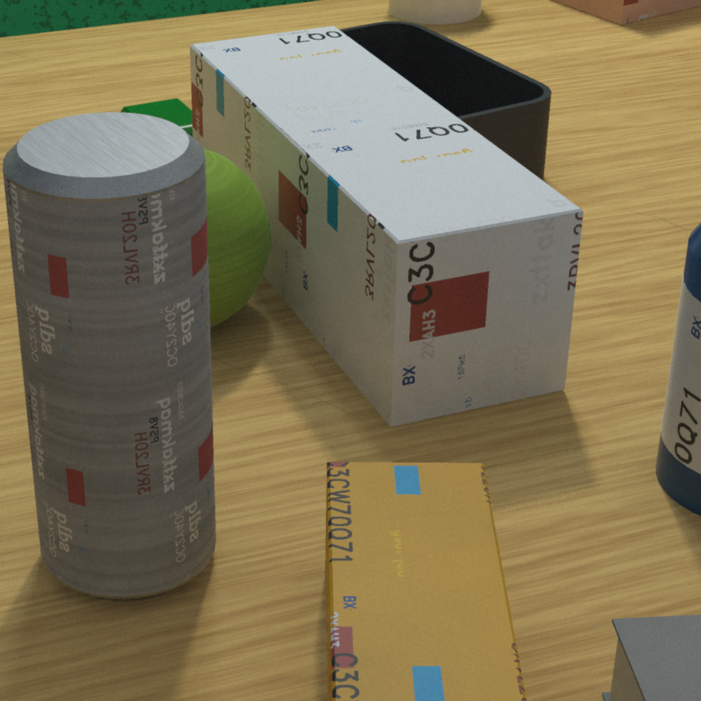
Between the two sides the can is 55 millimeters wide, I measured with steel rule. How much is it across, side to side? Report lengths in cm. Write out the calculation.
Actual size = 5.5 cm (as stated)
Answer: 5.5 cm
